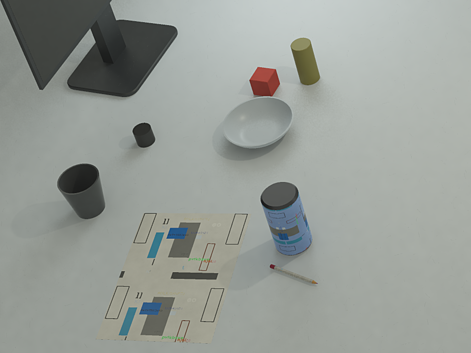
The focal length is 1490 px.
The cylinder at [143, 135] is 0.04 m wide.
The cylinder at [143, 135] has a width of 0.04 m.
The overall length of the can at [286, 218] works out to 0.15 m.
